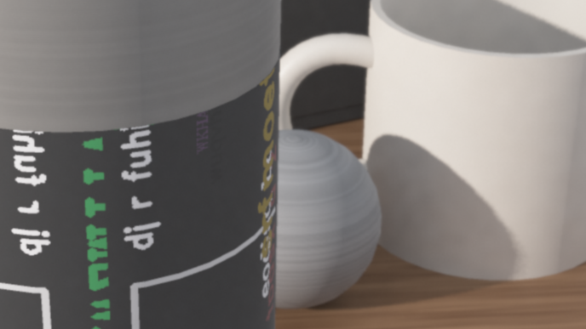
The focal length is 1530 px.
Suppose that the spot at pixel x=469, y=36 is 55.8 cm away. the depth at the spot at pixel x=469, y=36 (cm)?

55.8 cm

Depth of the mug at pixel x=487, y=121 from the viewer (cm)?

~48.1 cm

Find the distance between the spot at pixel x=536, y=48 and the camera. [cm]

~55.5 cm

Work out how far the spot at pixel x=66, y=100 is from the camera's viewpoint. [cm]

~25.3 cm

